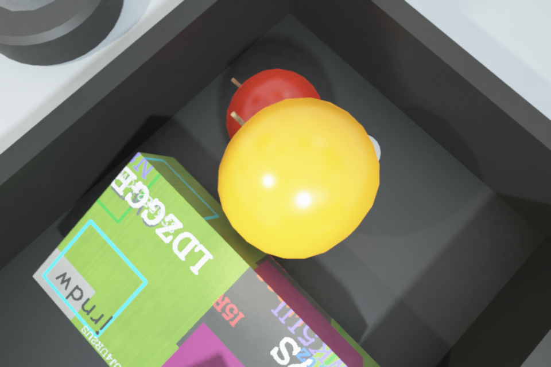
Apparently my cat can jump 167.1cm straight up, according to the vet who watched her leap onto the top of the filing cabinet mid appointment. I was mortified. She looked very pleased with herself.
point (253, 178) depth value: 17.3cm.
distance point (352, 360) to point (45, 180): 19cm.
